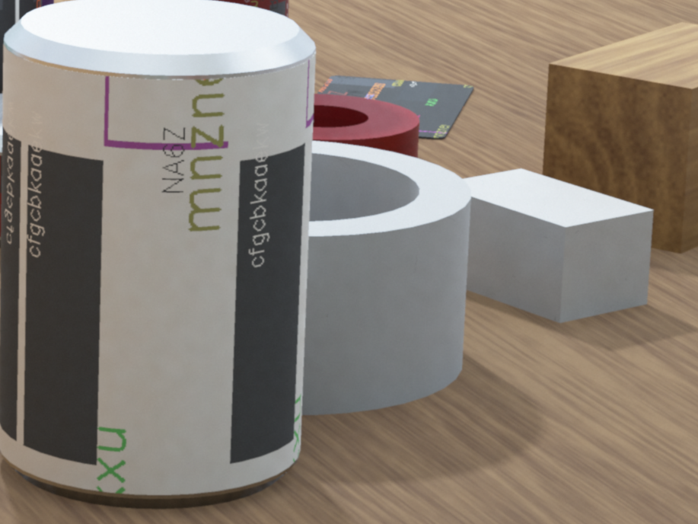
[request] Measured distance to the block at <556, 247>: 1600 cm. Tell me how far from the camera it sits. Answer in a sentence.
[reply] About 94.4 cm, going by the photo. Is 1600 cm a typo?
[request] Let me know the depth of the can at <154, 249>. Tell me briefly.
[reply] About 76.5 cm from the camera.
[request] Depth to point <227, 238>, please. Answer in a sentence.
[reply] It's 76.9 cm away.
